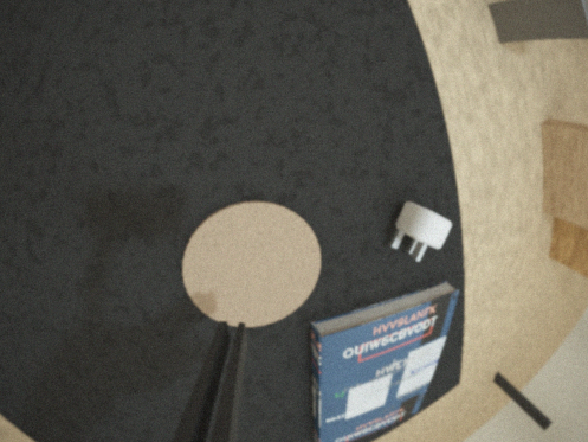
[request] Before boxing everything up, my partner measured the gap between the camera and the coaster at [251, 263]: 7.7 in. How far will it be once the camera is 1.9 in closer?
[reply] 5.8 in
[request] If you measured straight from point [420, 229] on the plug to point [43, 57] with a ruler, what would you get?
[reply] 11.2 in
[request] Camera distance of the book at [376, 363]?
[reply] 9.9 in
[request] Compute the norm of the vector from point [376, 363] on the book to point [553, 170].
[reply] 67.6 in
